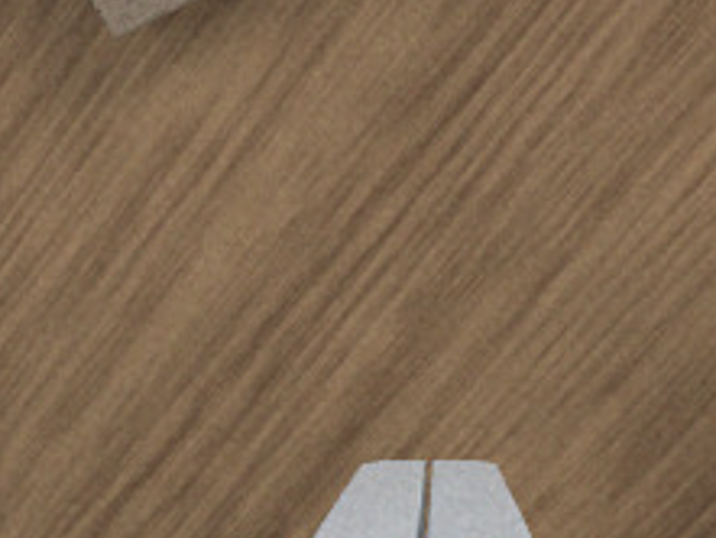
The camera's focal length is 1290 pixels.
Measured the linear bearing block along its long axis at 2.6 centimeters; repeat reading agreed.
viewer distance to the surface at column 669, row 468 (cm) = 38
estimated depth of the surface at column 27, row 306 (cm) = 37
